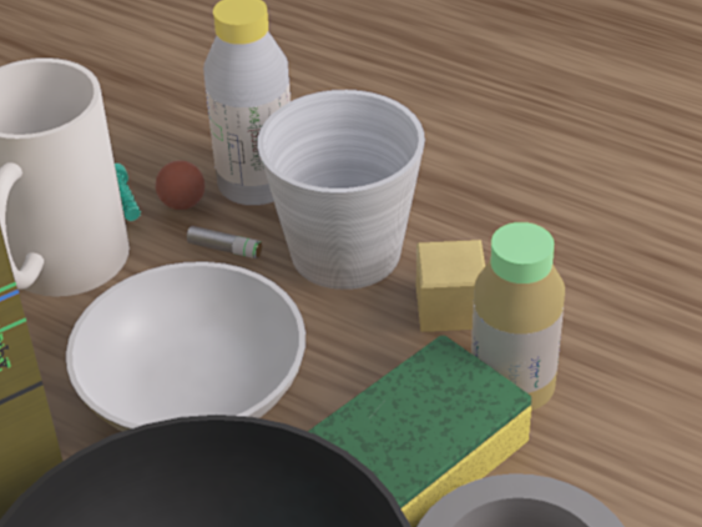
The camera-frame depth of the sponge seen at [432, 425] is 680 mm.
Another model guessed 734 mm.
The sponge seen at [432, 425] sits 680 mm from the camera.
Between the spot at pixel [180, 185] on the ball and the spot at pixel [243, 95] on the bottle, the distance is 71 mm.
